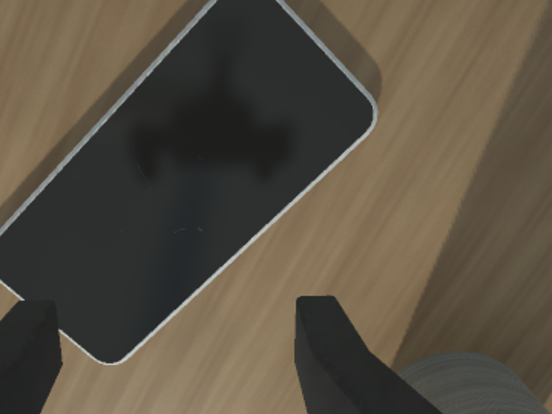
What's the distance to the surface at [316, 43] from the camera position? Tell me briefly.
That's 201 mm.

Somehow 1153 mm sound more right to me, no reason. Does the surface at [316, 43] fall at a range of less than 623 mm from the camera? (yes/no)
yes

